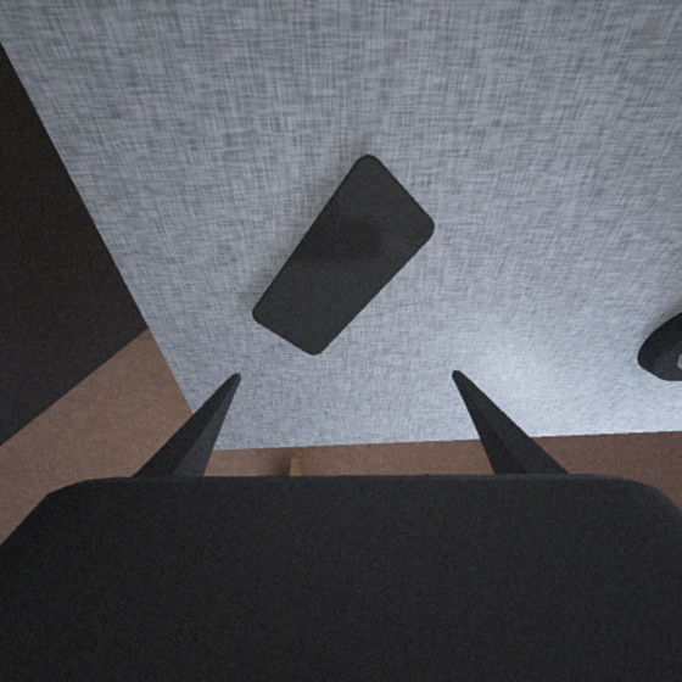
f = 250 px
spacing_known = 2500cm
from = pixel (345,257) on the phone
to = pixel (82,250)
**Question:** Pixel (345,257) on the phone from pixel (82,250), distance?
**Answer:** I think there's been a mix-up: it looks like 61.8cm, not 2500cm.

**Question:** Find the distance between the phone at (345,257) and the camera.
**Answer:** 19.7cm

